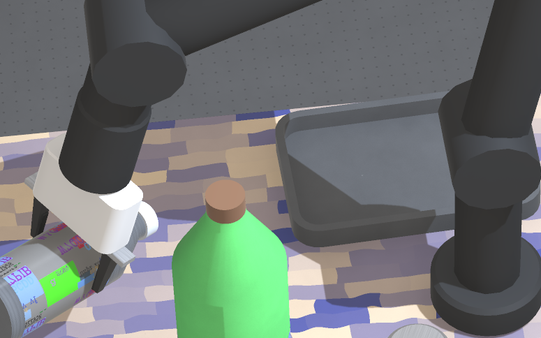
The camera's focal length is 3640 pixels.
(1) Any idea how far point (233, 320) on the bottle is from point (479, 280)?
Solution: ~0.31 m
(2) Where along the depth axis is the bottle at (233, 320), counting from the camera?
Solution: ~2.75 m
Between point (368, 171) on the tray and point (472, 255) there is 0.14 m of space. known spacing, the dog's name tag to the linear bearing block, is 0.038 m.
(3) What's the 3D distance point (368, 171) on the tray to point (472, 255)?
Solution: 0.14 m
